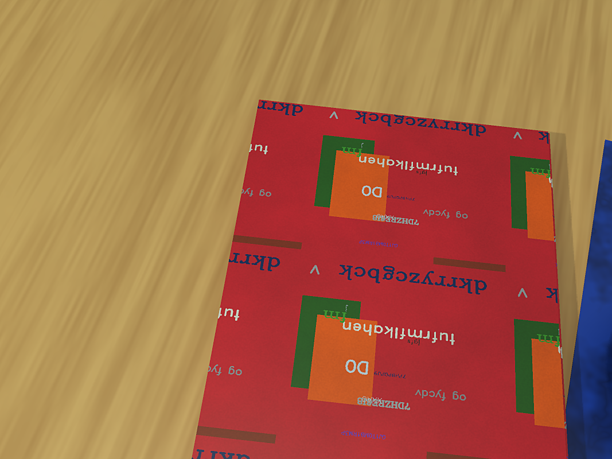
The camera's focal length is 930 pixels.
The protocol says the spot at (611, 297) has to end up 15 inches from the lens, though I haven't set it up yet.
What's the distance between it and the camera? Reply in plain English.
15.8 inches from the camera.

